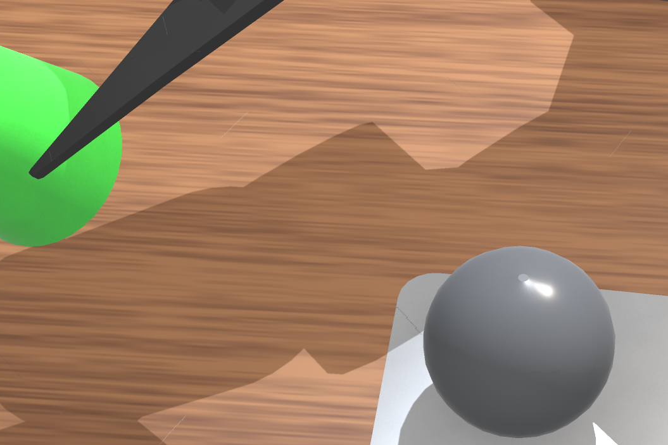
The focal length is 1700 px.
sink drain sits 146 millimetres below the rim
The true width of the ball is 65 millimetres.
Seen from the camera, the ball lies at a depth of 561 millimetres.
